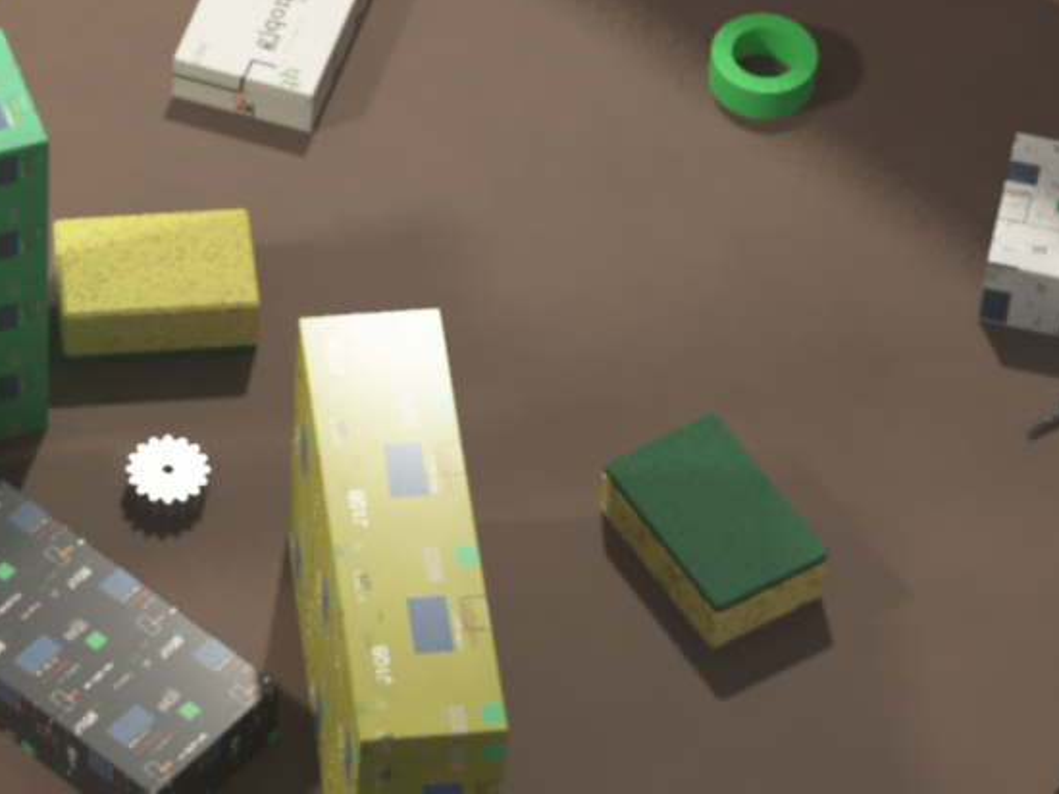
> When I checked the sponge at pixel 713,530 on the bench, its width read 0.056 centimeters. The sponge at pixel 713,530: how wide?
I think there's been a mix-up: it looks like 7 centimeters, not 0.056 centimeters.
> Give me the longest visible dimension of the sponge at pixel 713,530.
10 centimeters
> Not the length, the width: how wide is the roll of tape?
5 centimeters
